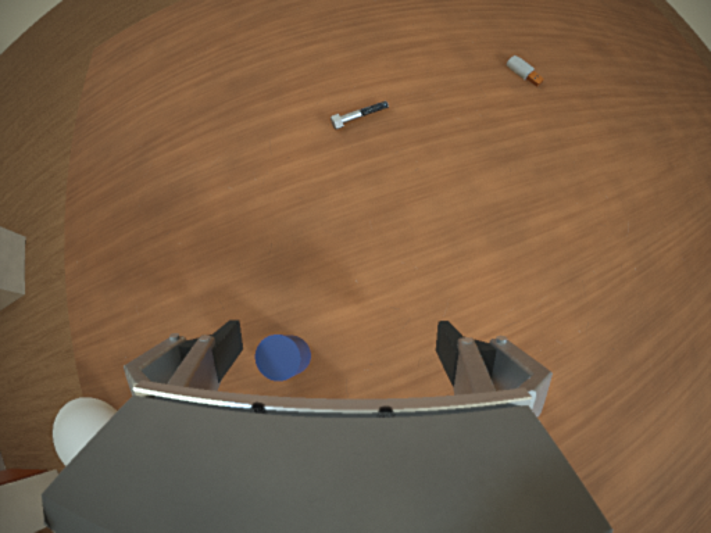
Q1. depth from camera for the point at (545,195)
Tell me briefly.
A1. 200 mm from the camera.

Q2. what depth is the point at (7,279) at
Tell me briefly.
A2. The point at (7,279) sits about 918 mm away.

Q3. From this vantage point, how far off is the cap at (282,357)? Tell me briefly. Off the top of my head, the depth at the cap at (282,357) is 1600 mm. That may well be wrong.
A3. Maybe 151 mm.

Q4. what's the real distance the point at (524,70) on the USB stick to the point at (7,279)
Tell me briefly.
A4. It comes to 1930 mm.

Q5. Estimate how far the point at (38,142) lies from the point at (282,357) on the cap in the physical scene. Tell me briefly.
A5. Around 2342 mm.

